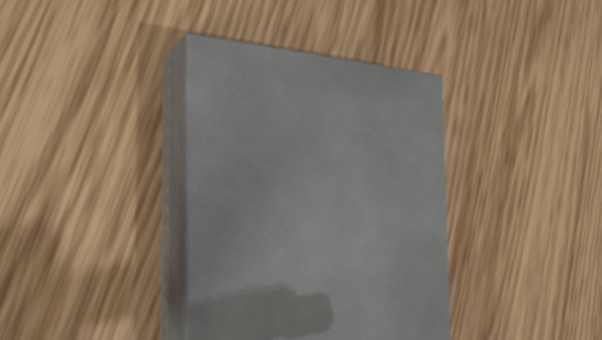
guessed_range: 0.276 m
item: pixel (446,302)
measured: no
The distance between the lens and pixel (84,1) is 0.166 m.
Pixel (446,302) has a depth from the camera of 0.206 m.
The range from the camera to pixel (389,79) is 0.197 m.
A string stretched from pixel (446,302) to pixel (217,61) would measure 0.141 m.
